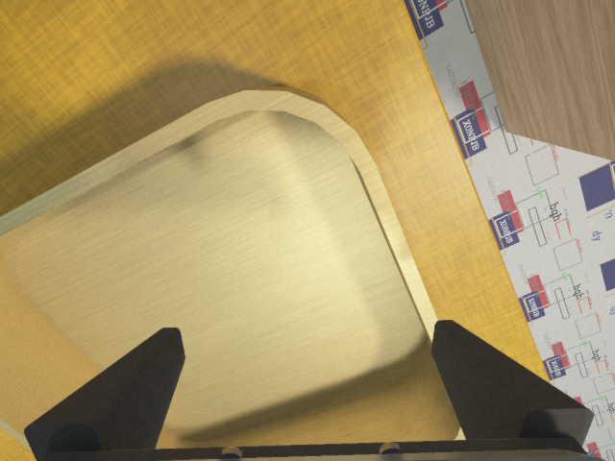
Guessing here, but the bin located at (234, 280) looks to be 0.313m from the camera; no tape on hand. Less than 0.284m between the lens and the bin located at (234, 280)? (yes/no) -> Yes.
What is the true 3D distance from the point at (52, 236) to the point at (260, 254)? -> 0.147m.
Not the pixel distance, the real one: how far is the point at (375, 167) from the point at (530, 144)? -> 0.906m.
